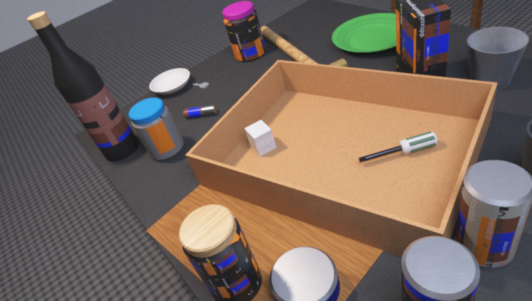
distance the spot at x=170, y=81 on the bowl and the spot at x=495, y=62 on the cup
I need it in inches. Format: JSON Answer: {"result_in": 28.5}
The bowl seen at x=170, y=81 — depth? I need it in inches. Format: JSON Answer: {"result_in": 39.4}
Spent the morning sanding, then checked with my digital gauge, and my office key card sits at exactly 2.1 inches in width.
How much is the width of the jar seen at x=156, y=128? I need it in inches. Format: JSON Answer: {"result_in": 2.8}
